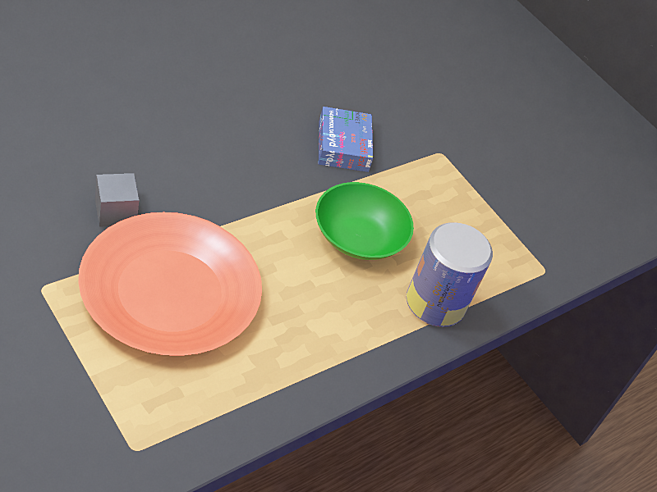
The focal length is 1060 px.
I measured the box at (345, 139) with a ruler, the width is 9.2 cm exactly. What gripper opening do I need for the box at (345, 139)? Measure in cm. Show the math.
Physical span = 9.2 cm (from the question)
So the width is 9.2 cm.
